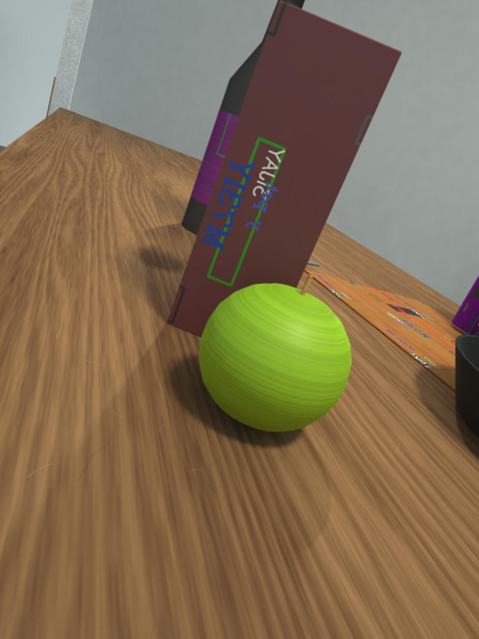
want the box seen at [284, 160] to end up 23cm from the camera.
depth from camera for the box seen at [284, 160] 26.8cm
